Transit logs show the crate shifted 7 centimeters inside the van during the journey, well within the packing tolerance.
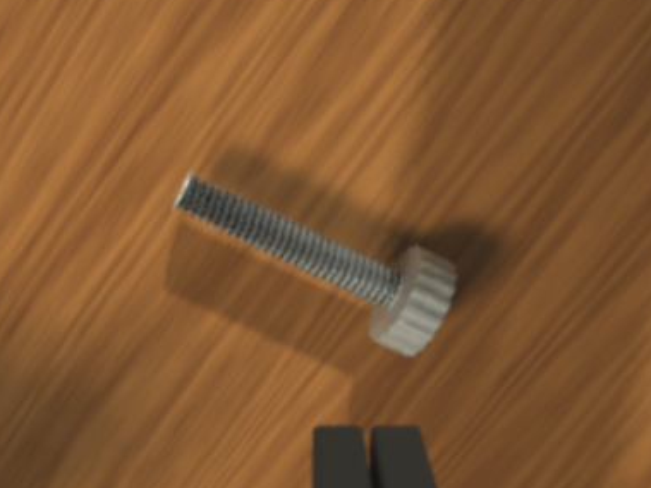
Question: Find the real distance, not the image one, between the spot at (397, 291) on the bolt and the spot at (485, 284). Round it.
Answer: 4 centimeters

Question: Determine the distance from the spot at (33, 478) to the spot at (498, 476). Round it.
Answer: 15 centimeters

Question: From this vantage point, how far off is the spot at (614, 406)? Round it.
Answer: 27 centimeters

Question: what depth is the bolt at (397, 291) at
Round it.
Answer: 23 centimeters

